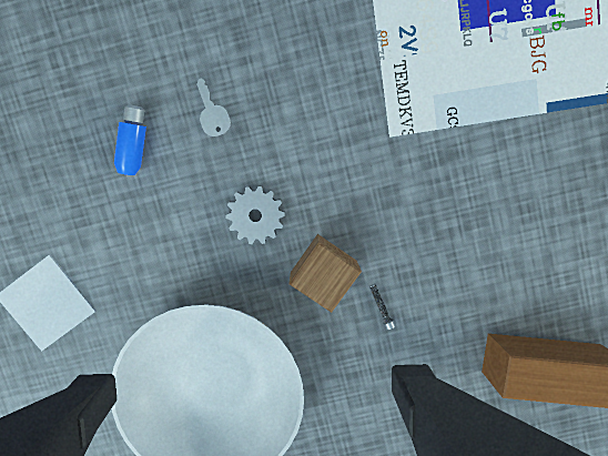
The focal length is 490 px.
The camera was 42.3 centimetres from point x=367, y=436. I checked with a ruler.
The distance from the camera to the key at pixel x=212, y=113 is 37.8 centimetres.
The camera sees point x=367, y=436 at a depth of 42.3 centimetres.
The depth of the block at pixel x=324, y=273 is 36.1 centimetres.
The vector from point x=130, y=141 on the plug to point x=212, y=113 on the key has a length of 6.5 centimetres.
